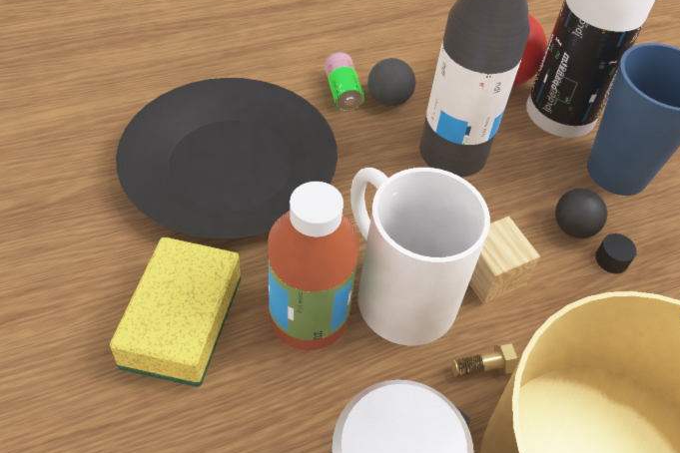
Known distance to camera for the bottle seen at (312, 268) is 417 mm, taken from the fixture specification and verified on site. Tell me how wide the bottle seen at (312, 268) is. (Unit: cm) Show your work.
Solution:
Distance = 41.7 cm (given)
Edge pixels: (269, 265), (355, 265)
Span in the image = 355 - 269 = 86 px
Focal length ≈ 710 px
Physical span = distance × span in the image / focal length = 41.7 × 86 / 710 = 5.1 cm
